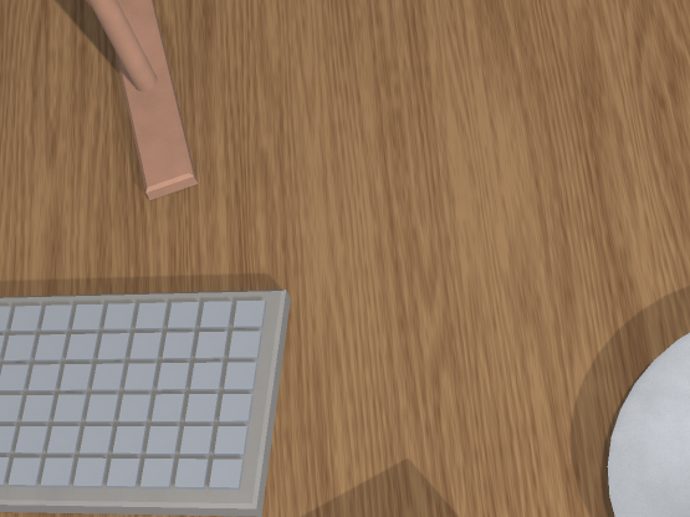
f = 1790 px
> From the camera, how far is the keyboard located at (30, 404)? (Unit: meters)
0.973 m
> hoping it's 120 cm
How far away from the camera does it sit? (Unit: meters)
0.973 m
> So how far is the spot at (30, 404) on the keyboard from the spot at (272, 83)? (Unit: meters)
0.248 m
